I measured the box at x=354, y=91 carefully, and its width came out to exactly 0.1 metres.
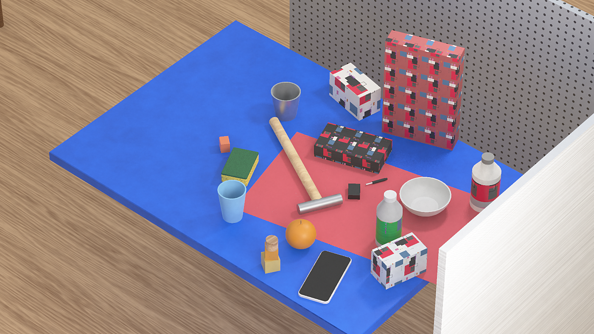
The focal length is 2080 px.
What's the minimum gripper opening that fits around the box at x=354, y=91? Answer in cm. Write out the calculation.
Real span = 10.0 cm, as given
Answer: 10.0 cm
